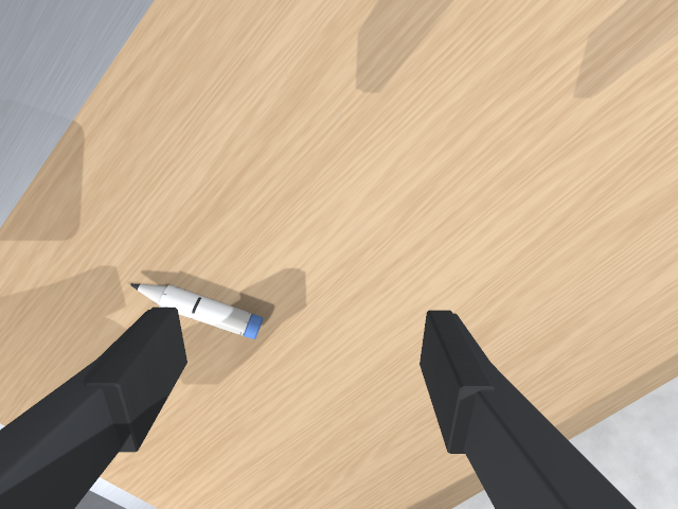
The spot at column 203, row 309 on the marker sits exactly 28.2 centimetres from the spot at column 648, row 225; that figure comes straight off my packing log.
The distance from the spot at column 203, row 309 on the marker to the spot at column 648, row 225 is 28.2 centimetres.
